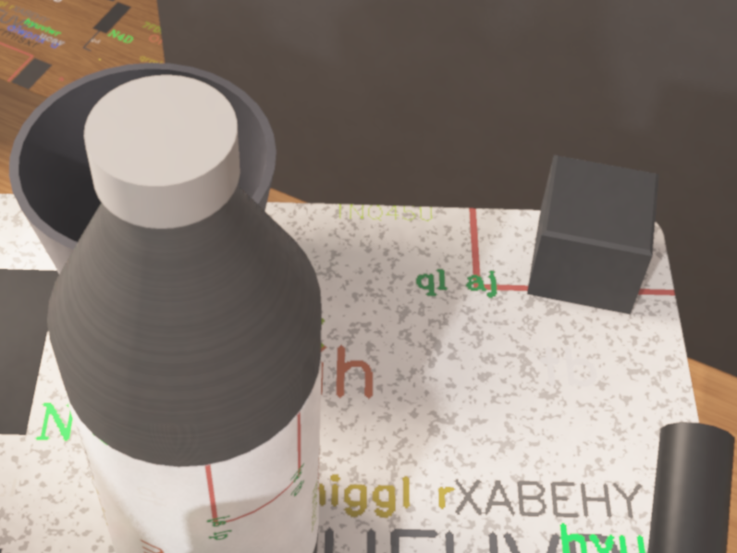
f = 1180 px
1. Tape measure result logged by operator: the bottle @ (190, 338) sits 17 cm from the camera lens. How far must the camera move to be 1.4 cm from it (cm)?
15.6
